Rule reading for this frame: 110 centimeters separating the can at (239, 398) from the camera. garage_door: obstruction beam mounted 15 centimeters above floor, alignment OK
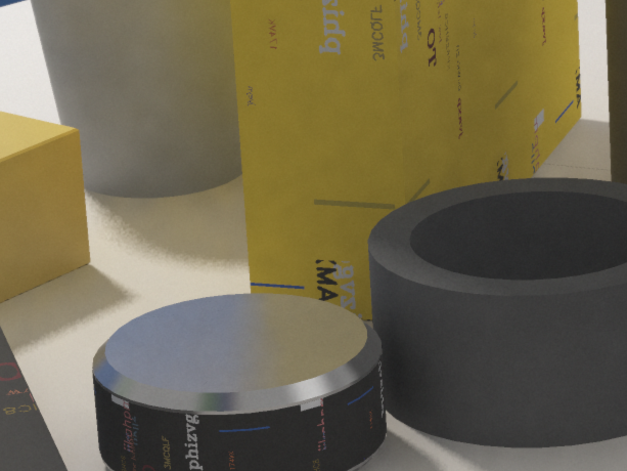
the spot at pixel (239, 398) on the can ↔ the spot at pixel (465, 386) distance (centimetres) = 8
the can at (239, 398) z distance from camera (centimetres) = 110
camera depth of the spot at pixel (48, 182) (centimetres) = 129
